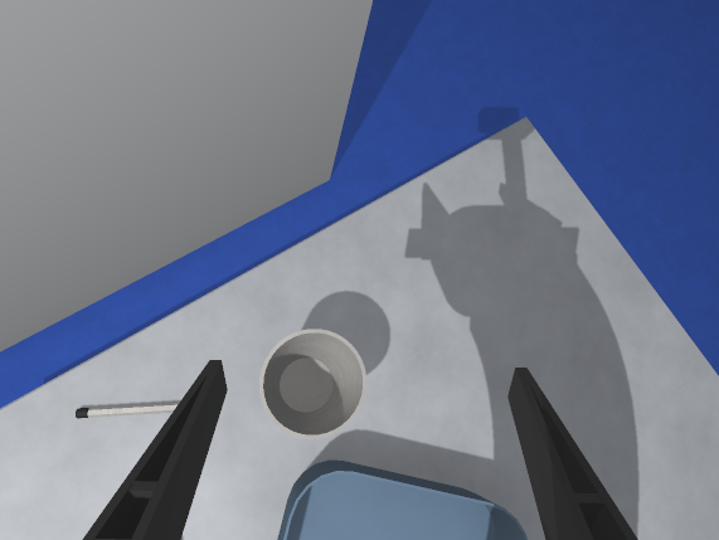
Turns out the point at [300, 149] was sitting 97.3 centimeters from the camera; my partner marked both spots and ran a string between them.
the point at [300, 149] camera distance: 97.3 centimeters
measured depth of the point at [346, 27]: 69.1 centimeters
